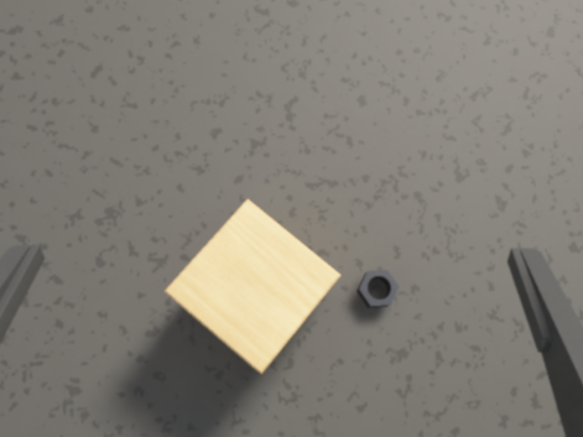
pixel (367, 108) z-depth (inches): 11.6
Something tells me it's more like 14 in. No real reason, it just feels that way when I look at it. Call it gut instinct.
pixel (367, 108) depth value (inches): 11.6
